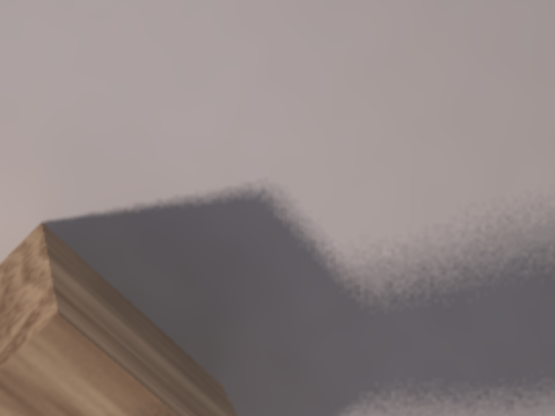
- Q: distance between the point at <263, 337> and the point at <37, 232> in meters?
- 0.043m.
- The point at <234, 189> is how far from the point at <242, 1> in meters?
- 0.027m.
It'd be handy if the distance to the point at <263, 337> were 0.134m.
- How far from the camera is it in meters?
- 0.137m.
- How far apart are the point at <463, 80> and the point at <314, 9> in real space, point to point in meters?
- 0.027m.
